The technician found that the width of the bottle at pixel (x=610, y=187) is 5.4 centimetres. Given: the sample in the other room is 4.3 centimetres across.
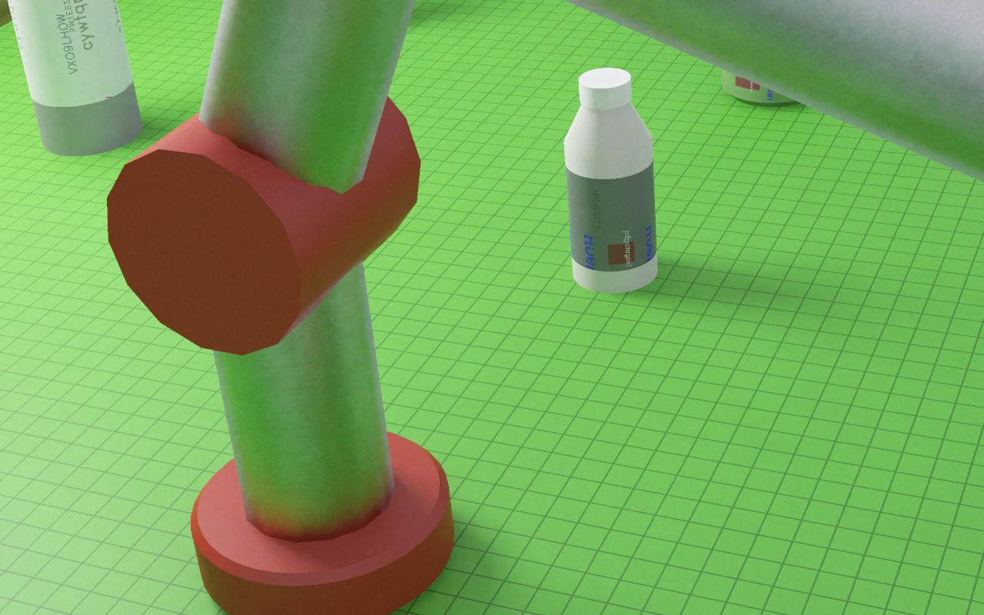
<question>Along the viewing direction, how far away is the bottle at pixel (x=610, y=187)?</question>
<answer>102.9 centimetres</answer>
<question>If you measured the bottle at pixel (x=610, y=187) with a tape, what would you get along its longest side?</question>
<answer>14.3 centimetres</answer>
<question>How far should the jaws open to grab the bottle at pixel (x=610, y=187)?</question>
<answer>5.4 centimetres</answer>
